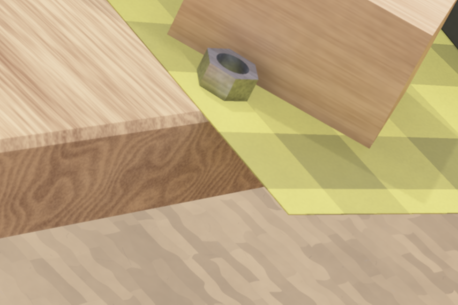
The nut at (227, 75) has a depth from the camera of 18.2 inches.
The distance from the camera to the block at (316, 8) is 18.4 inches.
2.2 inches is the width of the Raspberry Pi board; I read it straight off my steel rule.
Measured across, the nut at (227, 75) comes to 0.6 inches.
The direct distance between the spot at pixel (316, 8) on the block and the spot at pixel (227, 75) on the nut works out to 1.1 inches.
